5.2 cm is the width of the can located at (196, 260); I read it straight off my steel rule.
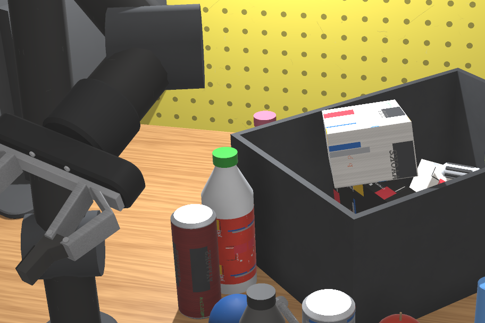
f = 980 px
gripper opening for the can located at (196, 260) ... 5.2 cm
